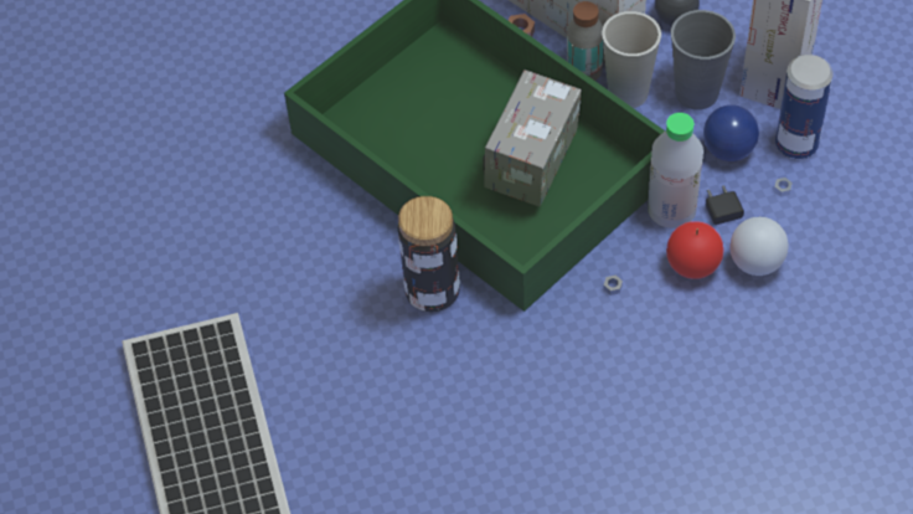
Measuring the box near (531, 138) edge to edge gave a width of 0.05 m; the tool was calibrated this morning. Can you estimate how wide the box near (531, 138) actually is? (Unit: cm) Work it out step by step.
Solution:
Physical size: about 5.0 cm (given)
No estimate is needed, so the answer is 5.0 cm.
